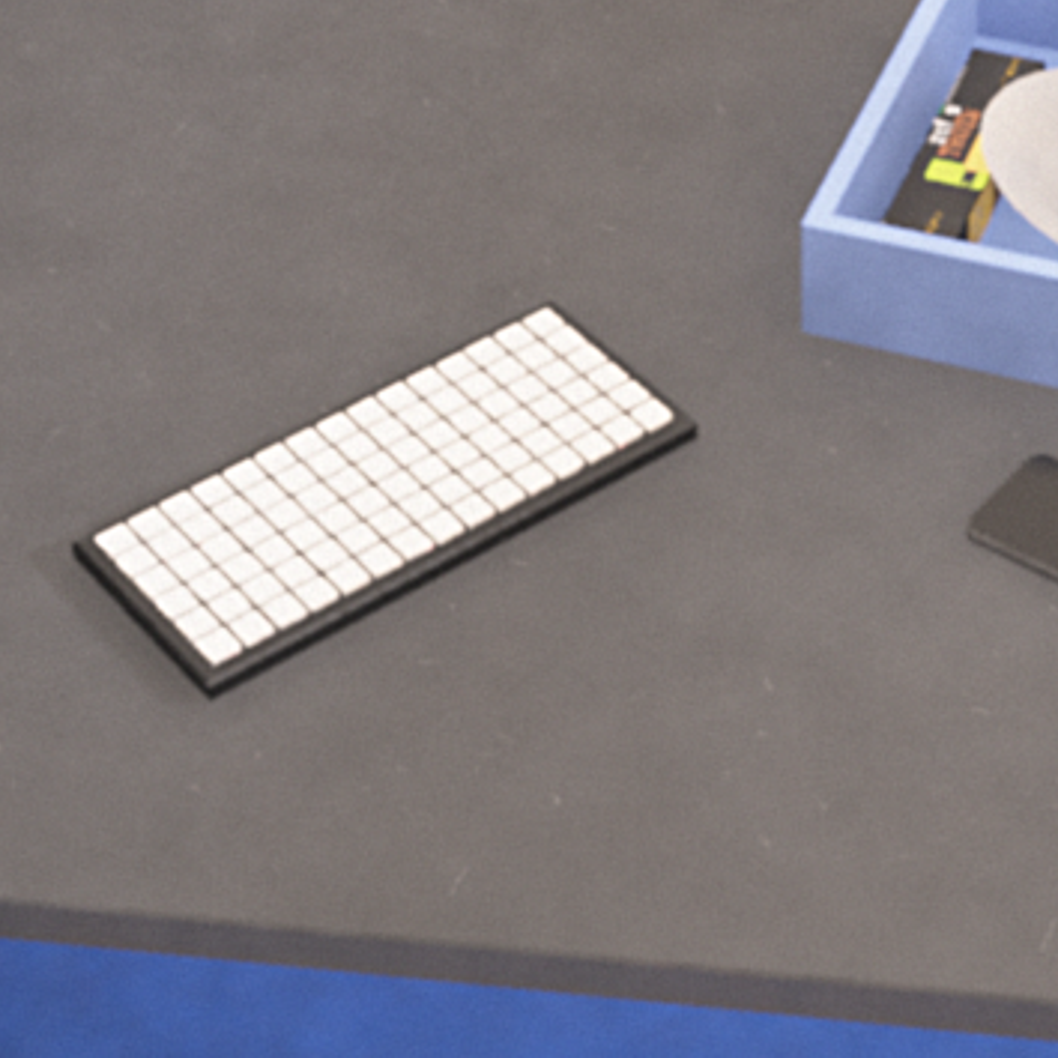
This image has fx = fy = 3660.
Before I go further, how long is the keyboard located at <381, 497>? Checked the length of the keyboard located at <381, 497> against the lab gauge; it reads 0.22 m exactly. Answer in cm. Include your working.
True size = 22.0 cm (given)
So the length is 22.0 cm.
